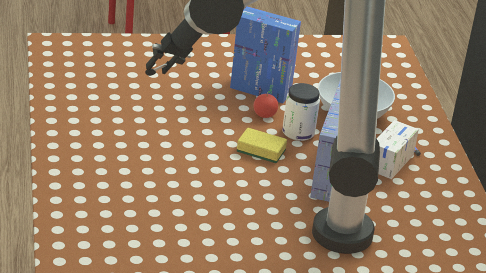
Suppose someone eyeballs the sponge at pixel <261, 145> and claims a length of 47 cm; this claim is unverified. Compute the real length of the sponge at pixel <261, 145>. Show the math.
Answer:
Distance from the camera ≈ 306.5 cm
Opposite edges: (239, 138), (284, 152)
Size in the image = √((284 - 239)² + (152 - 138)²) = 47 px
Focal length ≈ 1300 px
Physical size = distance from the camera × size in the image / focal length = 306.5 × 47 / 1300 = 11.1 cm
